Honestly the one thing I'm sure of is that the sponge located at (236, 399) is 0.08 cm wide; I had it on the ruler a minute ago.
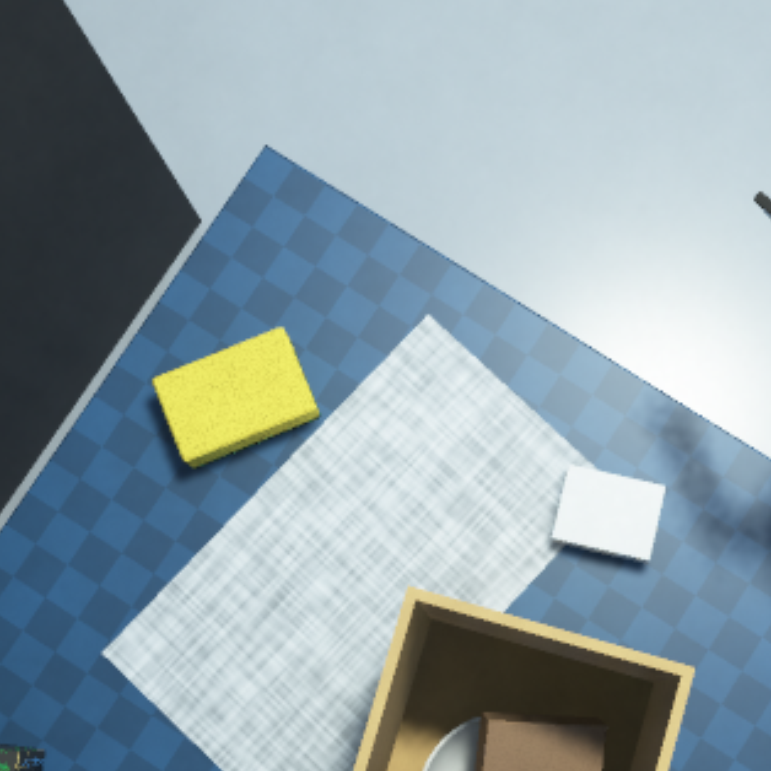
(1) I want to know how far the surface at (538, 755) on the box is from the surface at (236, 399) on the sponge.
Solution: approx 0.37 m
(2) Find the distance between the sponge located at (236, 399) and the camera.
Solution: That's 1.32 m.
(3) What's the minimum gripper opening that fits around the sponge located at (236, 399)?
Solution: I think there's been a mix-up: it looks like 0.08 m, not 0.08 cm.
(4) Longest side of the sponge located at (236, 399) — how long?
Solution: It's 0.11 m long.
